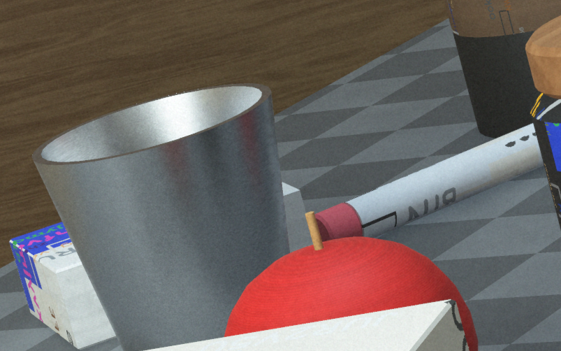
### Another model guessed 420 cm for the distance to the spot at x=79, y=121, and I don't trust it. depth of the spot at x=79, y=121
387.8 cm

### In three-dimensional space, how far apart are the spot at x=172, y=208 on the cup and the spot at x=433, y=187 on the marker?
16.3 cm

